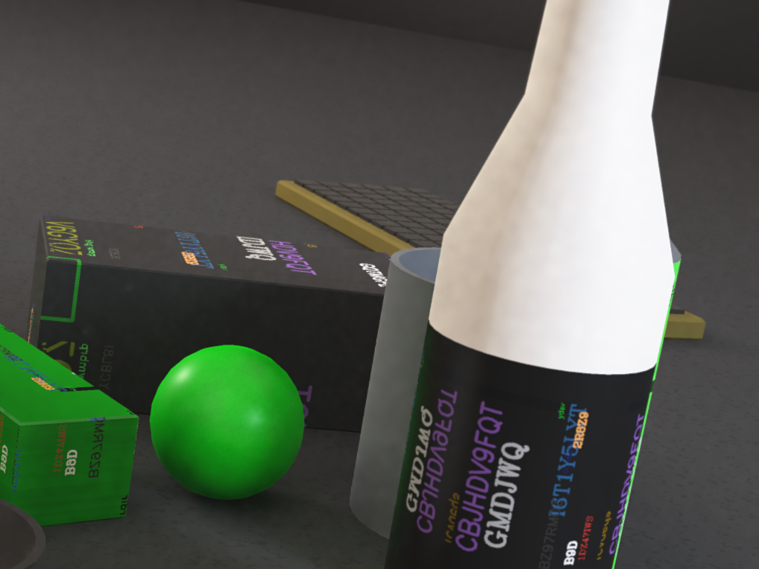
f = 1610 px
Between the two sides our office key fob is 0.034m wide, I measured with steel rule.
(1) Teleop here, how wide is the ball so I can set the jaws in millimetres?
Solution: 56 mm
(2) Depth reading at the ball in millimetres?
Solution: 565 mm
